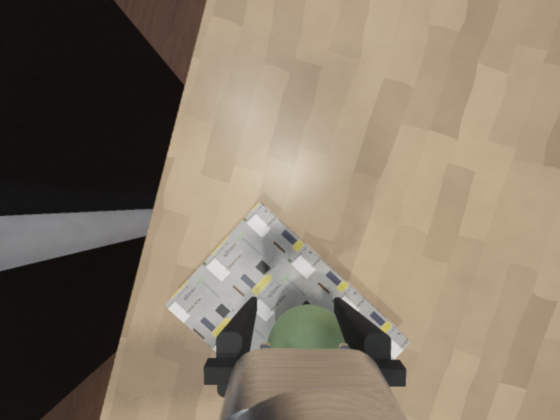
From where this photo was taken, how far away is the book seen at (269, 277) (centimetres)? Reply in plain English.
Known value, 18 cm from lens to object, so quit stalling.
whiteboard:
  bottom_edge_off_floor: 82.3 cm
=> 18 cm, as you mentioned.
